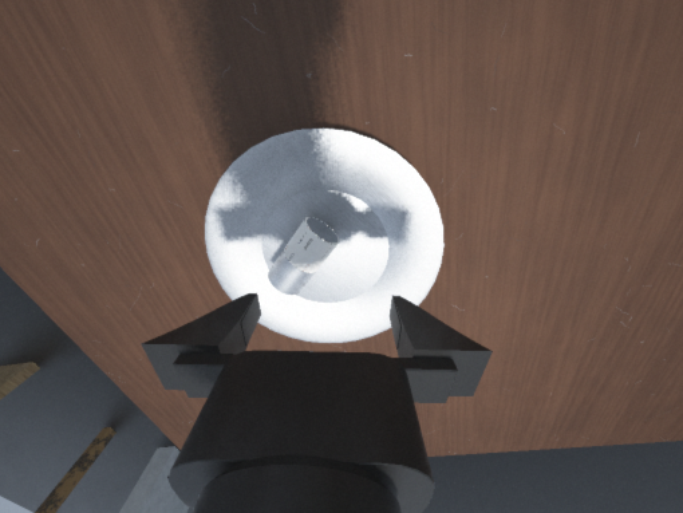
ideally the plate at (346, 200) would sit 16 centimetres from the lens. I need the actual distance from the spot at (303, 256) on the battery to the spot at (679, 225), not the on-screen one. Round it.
32 centimetres

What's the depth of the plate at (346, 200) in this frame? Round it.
20 centimetres

